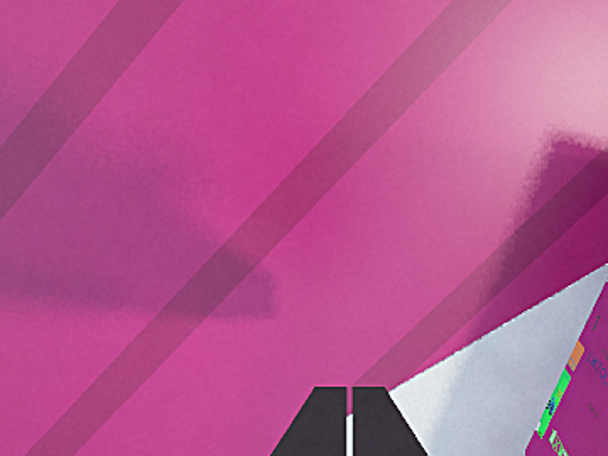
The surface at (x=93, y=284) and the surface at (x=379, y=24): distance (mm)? 94 millimeters
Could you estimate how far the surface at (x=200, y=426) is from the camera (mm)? 192 millimeters
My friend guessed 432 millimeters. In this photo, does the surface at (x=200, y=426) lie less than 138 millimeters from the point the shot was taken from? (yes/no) no
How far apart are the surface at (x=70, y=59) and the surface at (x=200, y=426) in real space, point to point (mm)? 102 millimeters
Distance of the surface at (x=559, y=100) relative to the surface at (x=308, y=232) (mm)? 69 millimeters
